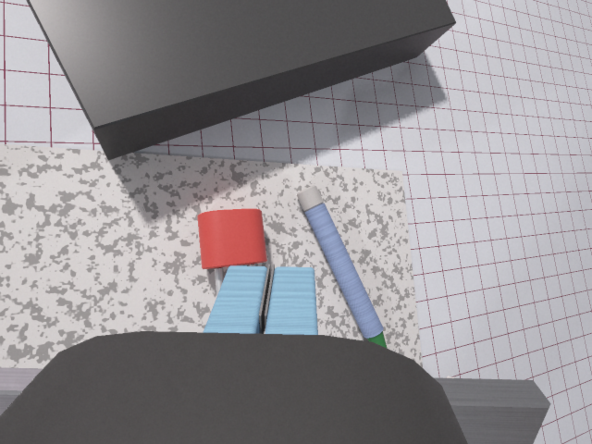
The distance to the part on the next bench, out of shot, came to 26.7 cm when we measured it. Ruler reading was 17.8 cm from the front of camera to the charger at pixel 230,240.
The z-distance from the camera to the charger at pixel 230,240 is 17.8 cm.
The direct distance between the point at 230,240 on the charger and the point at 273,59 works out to 10.1 cm.
